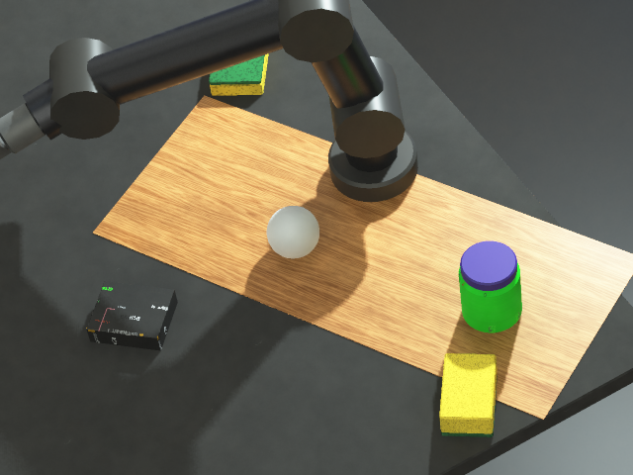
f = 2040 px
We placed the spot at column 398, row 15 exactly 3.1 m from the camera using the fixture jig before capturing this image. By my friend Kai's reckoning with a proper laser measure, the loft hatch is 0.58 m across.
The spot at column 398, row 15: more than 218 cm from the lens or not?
yep
